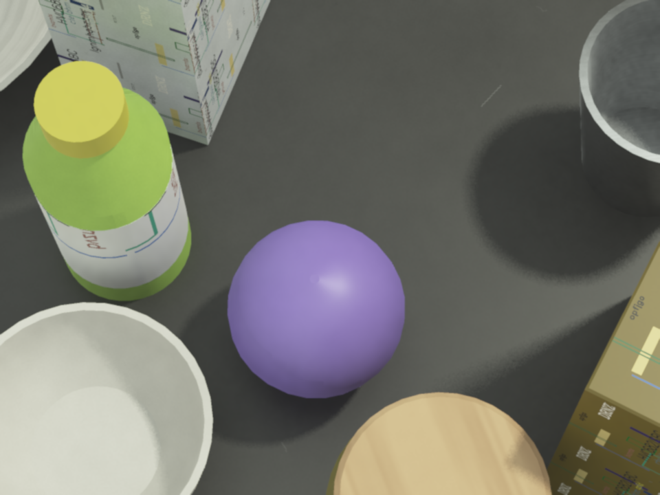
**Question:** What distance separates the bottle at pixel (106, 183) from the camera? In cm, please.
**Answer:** About 56.8cm

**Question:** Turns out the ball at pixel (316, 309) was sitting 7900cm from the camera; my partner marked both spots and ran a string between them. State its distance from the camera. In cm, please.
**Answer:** 7900cm can't be right. It looks like about 58.9cm.

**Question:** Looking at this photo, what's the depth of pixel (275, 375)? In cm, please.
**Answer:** About 60.4cm

